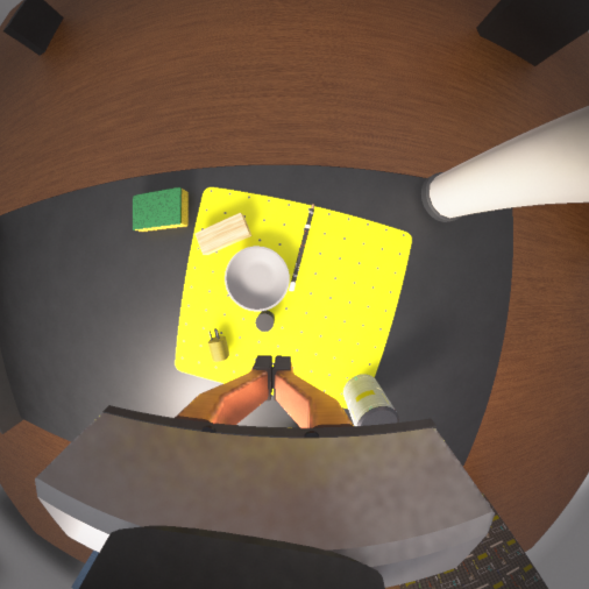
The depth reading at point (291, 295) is 438 mm.
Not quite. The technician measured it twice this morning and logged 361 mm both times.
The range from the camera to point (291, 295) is 361 mm.
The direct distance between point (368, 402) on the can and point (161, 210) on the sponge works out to 364 mm.
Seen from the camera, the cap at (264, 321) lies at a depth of 341 mm.
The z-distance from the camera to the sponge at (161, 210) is 317 mm.
